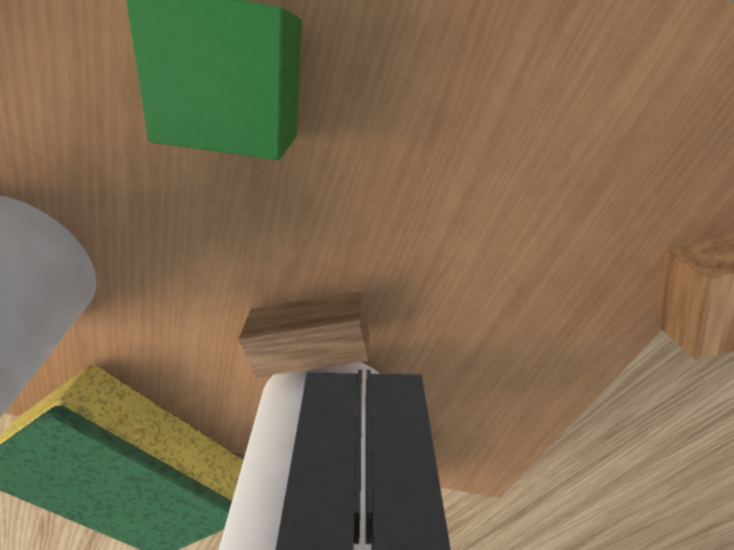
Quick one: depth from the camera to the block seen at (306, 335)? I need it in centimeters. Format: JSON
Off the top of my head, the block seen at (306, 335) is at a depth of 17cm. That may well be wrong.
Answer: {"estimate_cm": 13.9}
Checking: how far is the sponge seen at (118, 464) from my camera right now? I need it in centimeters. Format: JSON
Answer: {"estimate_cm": 16.5}
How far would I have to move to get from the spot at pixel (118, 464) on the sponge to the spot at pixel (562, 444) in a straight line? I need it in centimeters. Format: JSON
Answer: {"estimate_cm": 23.4}
